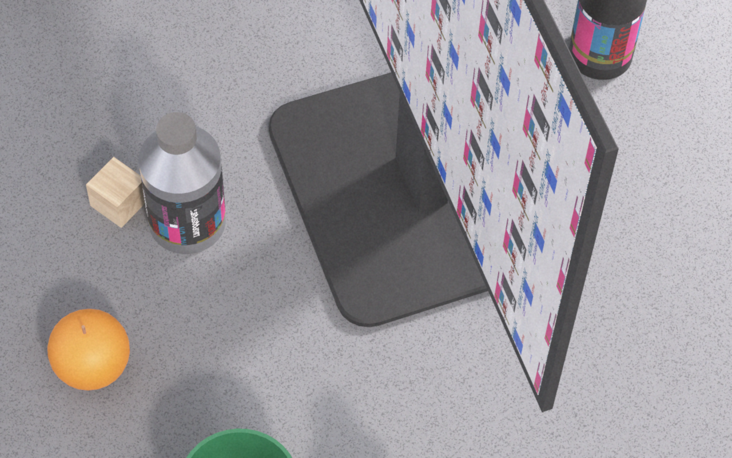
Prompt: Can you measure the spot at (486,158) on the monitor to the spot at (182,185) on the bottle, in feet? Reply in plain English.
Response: That's roughly 1 foot.

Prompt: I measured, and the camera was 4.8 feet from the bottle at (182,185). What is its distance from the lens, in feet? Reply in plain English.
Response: That's given as 4.8 feet.

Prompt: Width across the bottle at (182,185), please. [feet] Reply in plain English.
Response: 0.2 feet

